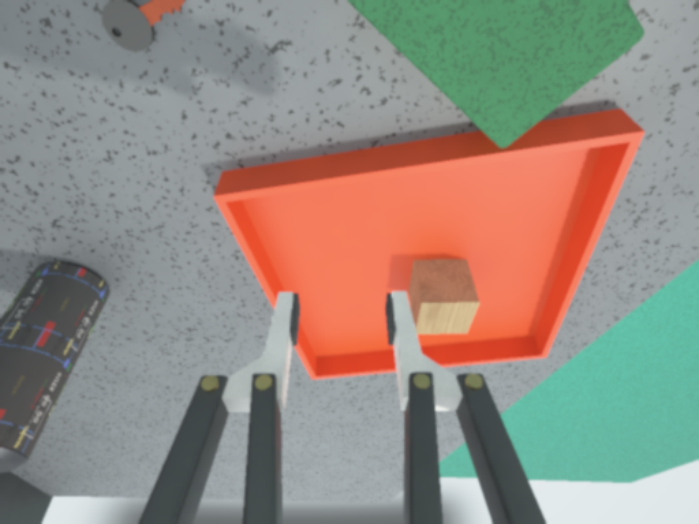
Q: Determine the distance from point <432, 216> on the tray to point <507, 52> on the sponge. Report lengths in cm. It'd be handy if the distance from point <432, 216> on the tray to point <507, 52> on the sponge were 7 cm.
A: 11
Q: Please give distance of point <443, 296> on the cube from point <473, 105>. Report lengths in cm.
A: 13
